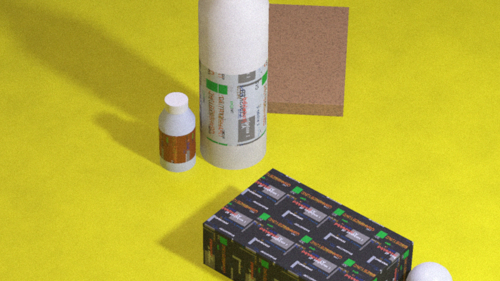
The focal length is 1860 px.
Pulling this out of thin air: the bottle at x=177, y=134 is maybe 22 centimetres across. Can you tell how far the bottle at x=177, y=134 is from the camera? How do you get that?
Real size ≈ 4.7 cm
Endpoints: (158, 132), (194, 132)
Size in pixels = 194 − 158 = 36 px
Depth = focal length × real size ÷ size in pixels = 1860 × 4.7 ÷ 36 = 242.8 cm
